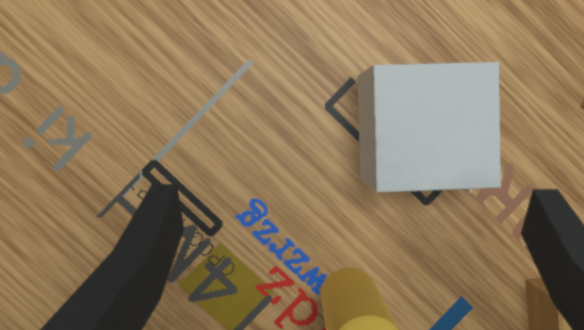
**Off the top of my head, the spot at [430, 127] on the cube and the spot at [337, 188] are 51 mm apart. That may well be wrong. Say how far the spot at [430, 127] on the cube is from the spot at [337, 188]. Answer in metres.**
0.066 metres

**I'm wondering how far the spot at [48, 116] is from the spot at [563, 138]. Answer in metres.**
0.246 metres

